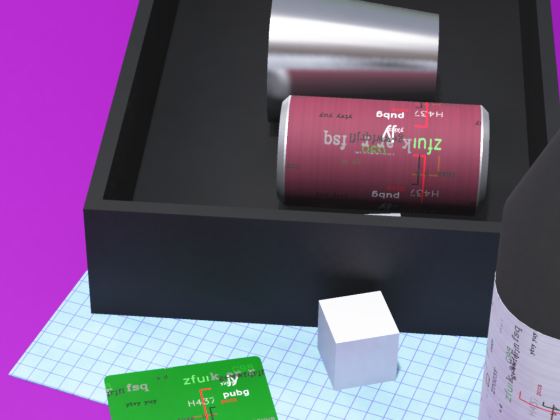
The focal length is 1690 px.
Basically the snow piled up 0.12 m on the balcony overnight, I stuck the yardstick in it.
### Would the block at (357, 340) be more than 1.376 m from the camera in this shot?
no

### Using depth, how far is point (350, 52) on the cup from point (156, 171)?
0.141 m

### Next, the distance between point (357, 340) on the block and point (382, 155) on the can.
0.137 m

